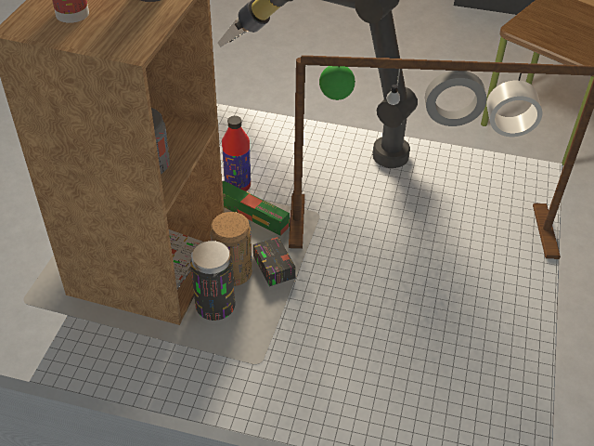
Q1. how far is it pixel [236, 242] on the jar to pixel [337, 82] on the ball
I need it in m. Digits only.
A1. 0.36

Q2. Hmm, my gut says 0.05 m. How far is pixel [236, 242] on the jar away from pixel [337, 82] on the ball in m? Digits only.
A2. 0.36

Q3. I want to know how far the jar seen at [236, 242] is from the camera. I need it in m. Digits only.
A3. 1.52

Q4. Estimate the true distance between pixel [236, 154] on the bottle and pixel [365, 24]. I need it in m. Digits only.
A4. 2.39

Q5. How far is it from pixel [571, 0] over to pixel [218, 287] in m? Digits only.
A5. 2.38

